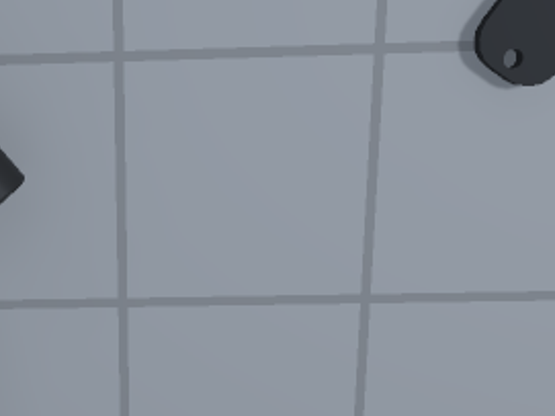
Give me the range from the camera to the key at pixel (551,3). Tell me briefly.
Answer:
About 20.4 cm from the camera.
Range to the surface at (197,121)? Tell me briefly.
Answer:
Around 19.8 cm.
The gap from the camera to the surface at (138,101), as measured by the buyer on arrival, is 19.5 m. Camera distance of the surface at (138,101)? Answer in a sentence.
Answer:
About 19.5 cm, going by the photo. Is 19.5 m a typo?
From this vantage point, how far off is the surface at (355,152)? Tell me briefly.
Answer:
20.6 cm from the camera.
